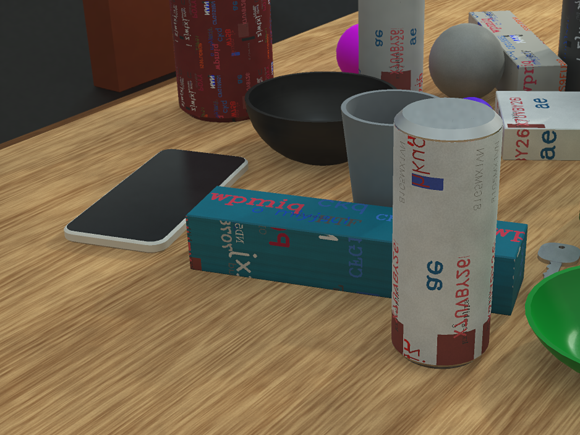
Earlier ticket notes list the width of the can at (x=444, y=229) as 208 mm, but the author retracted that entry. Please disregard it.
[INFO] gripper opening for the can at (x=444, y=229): 51 mm
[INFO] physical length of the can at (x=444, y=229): 139 mm
